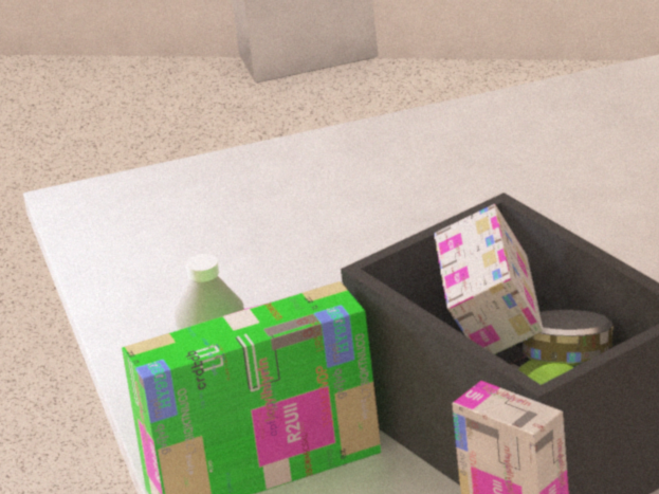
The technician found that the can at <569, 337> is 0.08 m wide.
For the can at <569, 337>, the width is 0.08 m.
